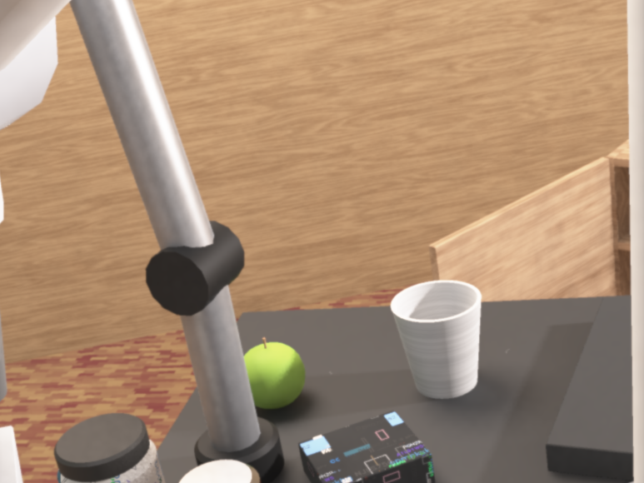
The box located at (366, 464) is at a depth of 78.2 centimetres.
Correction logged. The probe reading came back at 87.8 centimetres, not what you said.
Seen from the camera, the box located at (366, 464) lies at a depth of 87.8 centimetres.
